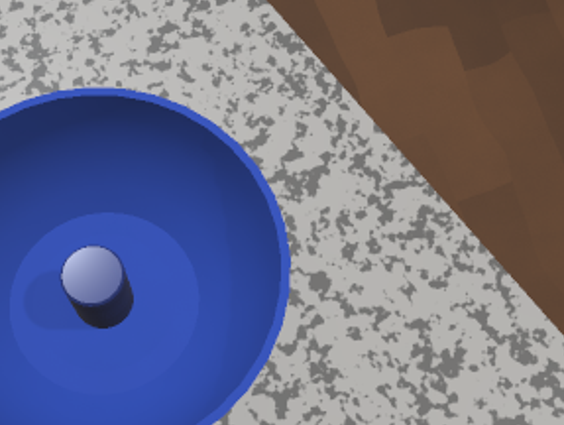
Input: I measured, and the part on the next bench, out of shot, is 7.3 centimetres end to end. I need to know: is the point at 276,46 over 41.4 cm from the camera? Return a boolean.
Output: False
